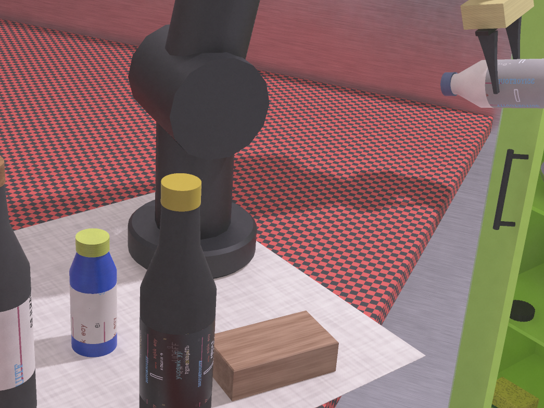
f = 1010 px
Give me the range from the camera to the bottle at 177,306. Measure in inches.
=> 30.1 in
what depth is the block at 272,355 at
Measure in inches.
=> 35.3 in
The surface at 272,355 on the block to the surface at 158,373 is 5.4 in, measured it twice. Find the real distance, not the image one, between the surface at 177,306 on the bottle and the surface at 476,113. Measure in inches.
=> 35.8 in
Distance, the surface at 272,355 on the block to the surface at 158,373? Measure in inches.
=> 5.4 in
